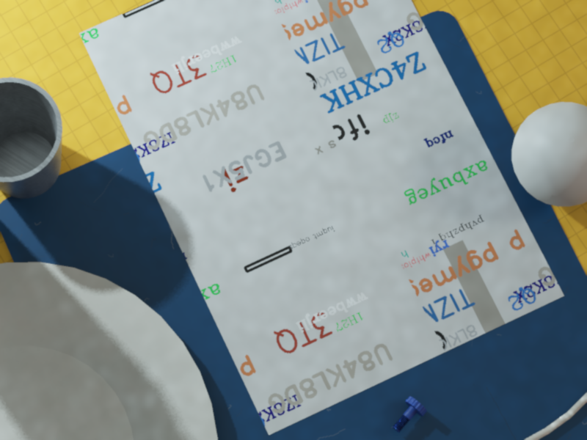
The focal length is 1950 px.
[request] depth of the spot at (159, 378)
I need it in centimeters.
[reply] approx. 123 centimetres
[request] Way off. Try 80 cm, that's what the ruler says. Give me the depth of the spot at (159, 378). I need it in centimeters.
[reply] 80 centimetres
